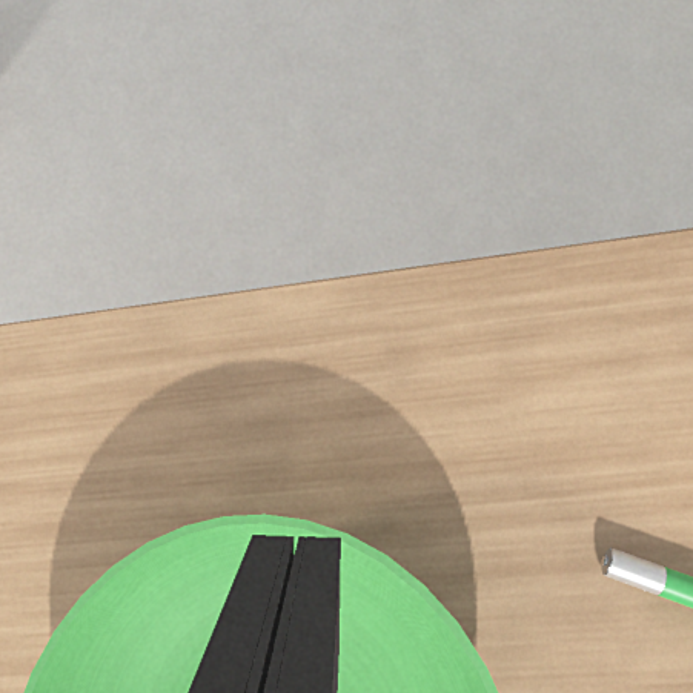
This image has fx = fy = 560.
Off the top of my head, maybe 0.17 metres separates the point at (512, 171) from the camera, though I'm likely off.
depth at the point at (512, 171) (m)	1.14
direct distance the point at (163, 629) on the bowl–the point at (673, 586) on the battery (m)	0.19
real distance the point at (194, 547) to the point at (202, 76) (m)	1.34
